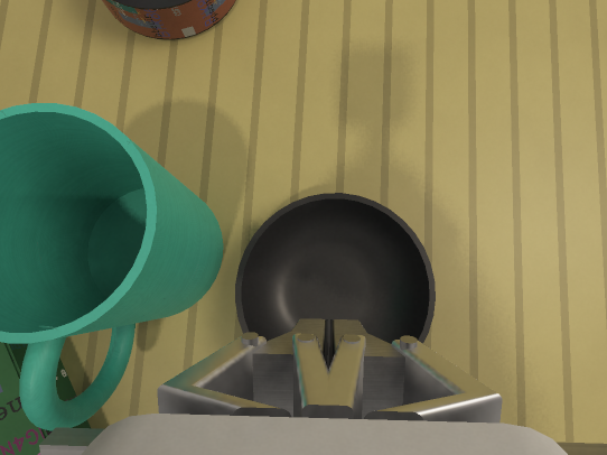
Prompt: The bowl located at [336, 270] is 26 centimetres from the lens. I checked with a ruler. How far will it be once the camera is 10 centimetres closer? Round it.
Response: It works out to 16 centimetres.

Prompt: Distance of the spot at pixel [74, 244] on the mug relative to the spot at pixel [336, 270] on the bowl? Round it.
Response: Straight line: 16 centimetres.

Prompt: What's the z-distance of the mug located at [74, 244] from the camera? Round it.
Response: The depth is 25 centimetres.

